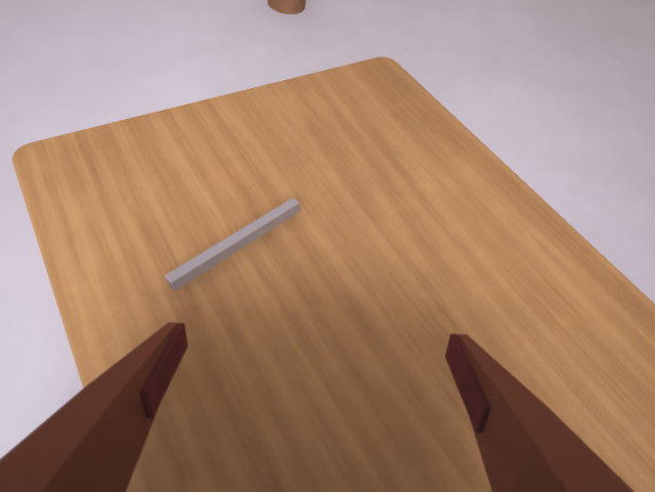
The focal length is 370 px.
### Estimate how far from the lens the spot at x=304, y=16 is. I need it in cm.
Roughly 26.8 centimetres from the viewpoint.

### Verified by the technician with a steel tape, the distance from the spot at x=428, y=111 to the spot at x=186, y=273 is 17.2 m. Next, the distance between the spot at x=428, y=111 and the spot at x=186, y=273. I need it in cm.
I think there's been a mix-up: it looks like 17.2 centimetres, not 17.2 m.

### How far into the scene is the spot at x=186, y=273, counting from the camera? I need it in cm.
That's 14 centimetres.

